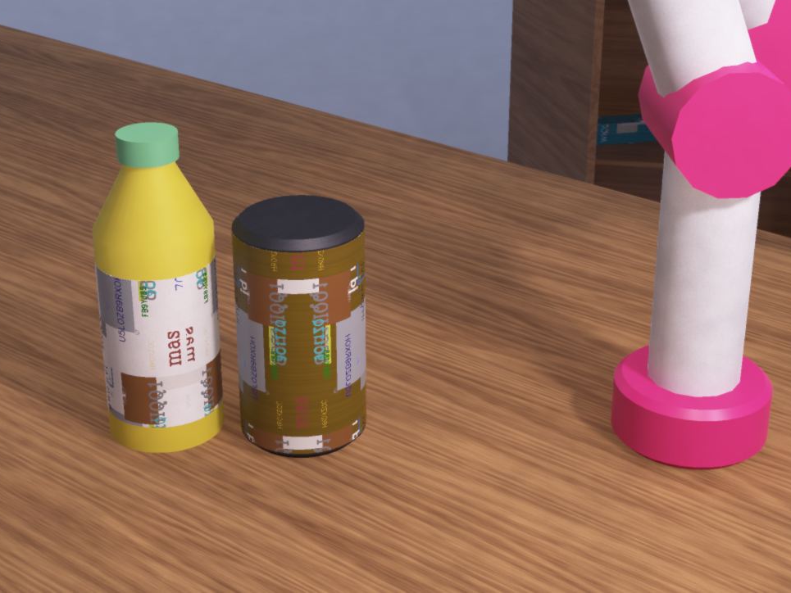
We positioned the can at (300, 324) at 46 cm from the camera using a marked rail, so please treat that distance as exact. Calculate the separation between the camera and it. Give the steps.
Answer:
Distance ≈ 46.0 cm (your figure)
There's nothing to calculate: the depth is 46.0 cm.
